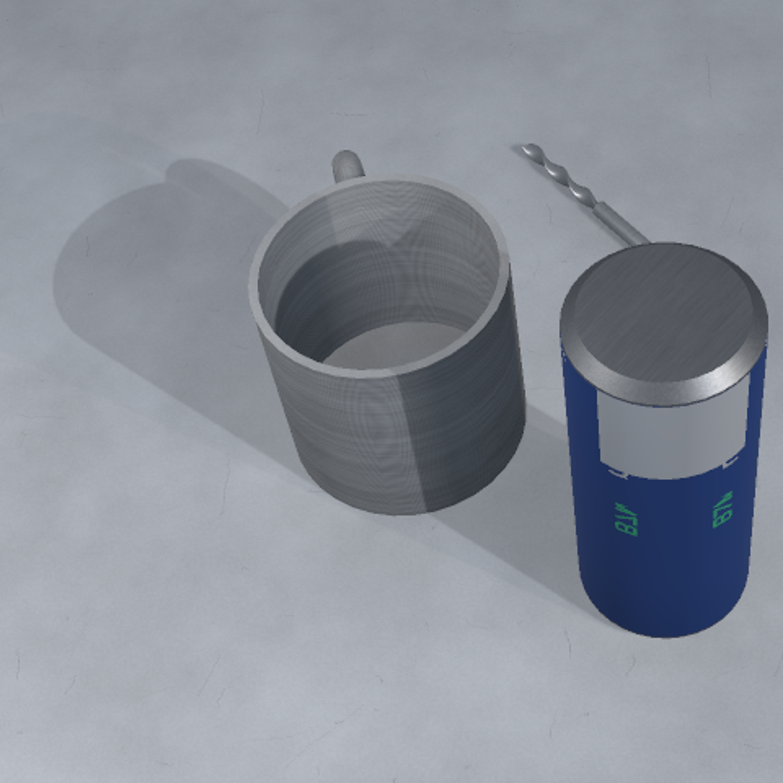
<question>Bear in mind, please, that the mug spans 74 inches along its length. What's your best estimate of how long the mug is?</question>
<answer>That 74 inches doesn't fit this picture. I'd estimate 4.4 inches.</answer>
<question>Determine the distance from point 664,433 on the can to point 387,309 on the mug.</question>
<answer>7.4 inches</answer>
